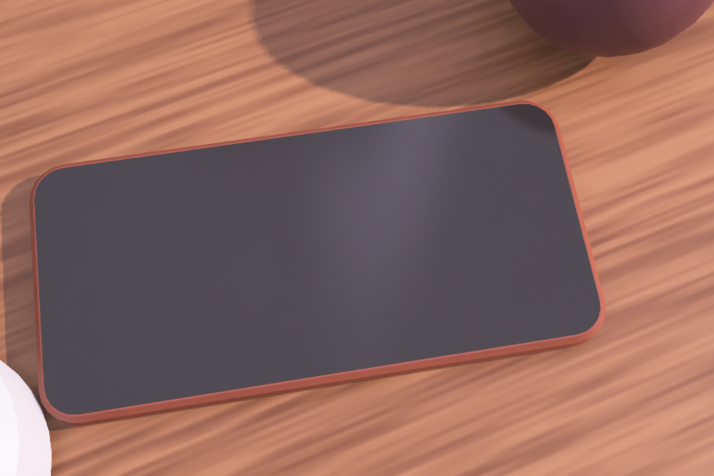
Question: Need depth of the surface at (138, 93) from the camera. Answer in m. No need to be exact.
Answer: Maybe 0.29 m.

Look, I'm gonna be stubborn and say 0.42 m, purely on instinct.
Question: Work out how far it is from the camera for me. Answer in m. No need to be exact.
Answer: Estimated at 0.29 m.

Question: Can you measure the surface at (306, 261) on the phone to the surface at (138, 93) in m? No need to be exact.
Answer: About 0.08 m apart.

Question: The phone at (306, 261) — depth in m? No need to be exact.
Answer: Maybe 0.27 m.

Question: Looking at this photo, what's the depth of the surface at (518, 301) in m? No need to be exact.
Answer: That's 0.26 m.

